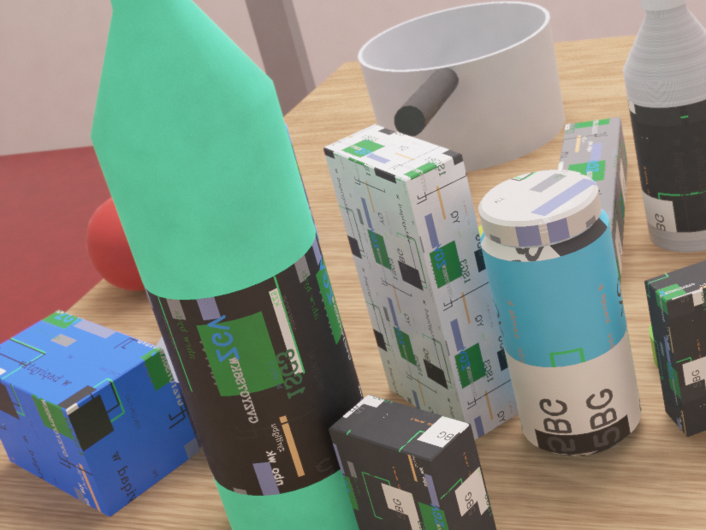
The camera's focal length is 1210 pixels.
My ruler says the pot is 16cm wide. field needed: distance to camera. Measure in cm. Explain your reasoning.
Physical size = 16.0 cm (as stated)
Opposite edges: (373, 108), (557, 69)
Apparent size = √((557 − 373)² + (108 − 69)²) = 188 px
Depth = focal length × physical size / apparent size = 1210 × 16.0 / 188 = 103.0 cm
